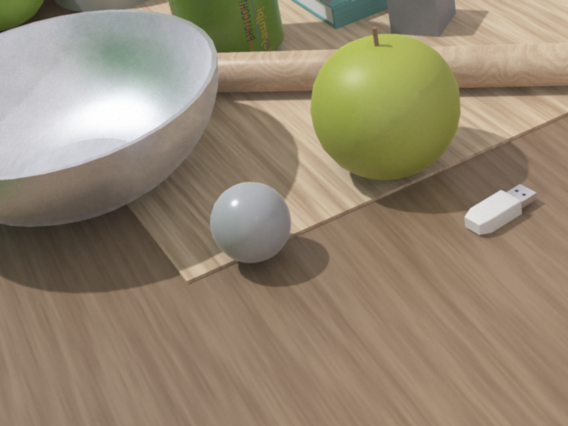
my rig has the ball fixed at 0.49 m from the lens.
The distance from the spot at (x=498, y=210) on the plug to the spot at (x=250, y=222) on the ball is 0.11 m.
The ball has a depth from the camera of 0.49 m.
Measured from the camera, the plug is 0.51 m away.
